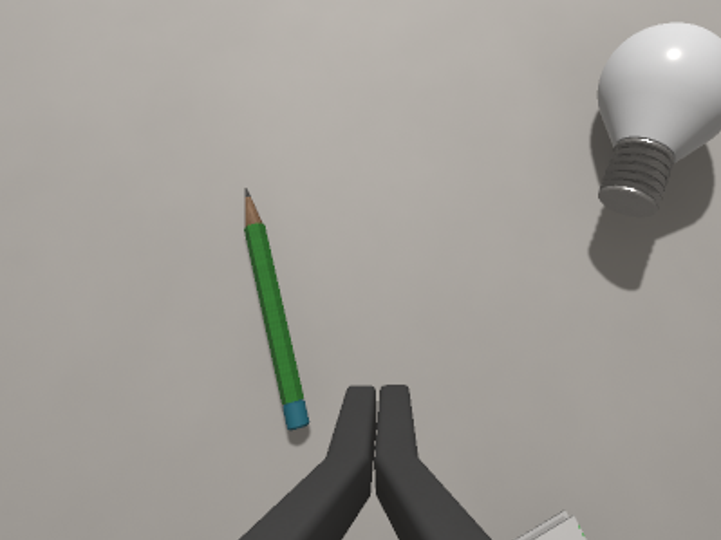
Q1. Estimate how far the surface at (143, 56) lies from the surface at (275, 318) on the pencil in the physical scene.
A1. 147 mm

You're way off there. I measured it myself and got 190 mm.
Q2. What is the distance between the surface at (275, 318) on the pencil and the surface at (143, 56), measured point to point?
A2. 190 mm

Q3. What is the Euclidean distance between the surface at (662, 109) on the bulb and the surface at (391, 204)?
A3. 159 mm

